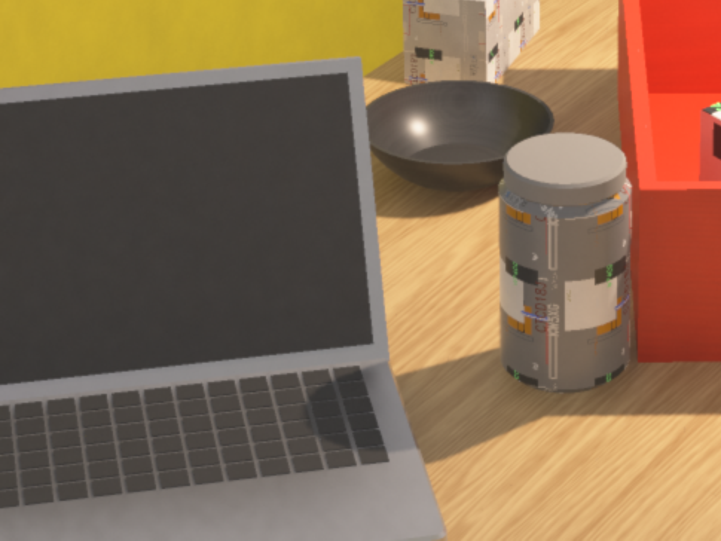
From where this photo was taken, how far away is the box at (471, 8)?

Roughly 2.11 metres.

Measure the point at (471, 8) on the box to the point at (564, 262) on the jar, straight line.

Roughly 0.45 metres.

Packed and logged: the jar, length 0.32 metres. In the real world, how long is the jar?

0.32 metres.

